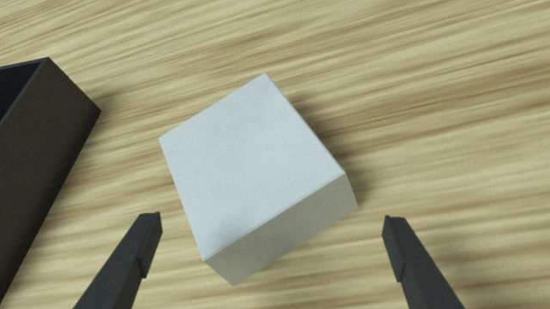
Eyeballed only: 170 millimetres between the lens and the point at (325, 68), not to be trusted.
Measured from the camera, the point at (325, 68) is 237 millimetres away.
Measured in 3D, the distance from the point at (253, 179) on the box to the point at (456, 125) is 94 millimetres.
